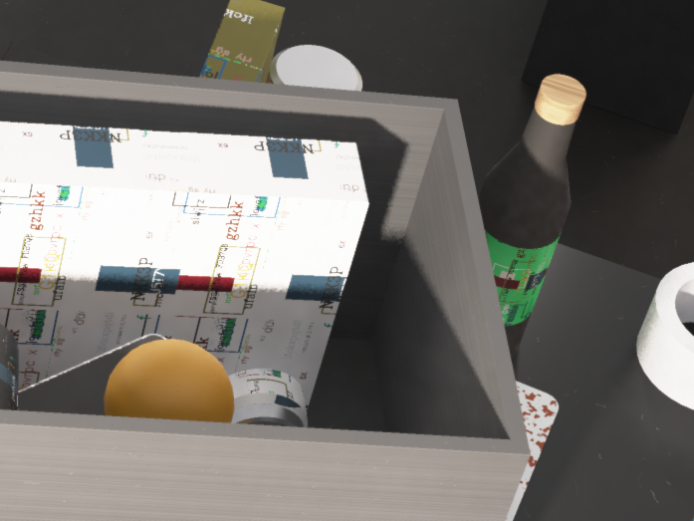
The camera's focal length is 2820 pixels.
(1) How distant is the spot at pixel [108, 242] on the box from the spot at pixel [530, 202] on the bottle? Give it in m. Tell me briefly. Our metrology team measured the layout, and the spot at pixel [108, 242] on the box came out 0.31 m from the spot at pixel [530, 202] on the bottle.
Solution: No need to estimate: it's 0.31 m.
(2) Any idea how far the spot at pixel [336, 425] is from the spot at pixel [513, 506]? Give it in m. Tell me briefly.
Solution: I get 0.13 m.
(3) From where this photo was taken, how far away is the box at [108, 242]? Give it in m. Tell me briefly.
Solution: The camera is 1.74 m from the box at [108, 242].
